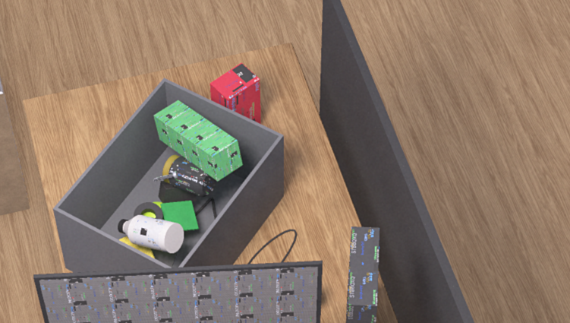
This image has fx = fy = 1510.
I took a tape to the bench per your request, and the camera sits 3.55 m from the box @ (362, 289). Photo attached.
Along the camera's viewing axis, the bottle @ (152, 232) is 3.82 m out.
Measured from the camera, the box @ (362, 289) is 3.55 m away.
